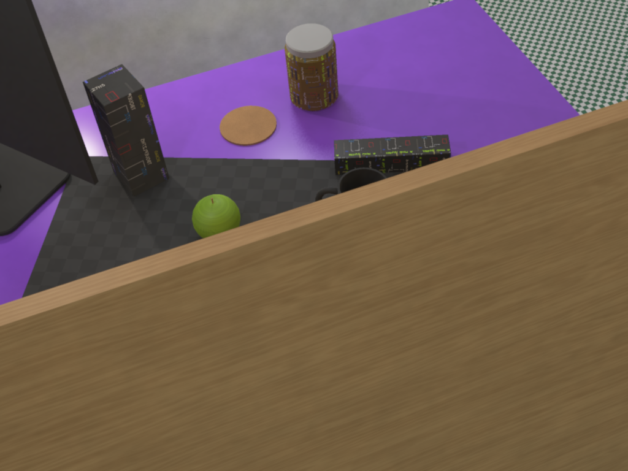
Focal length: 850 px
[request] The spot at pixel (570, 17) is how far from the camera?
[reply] 265.6 centimetres.
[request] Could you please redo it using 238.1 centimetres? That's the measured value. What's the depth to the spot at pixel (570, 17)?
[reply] 238.1 centimetres.
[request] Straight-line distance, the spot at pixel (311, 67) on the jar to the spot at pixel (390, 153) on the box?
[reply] 18.1 centimetres.
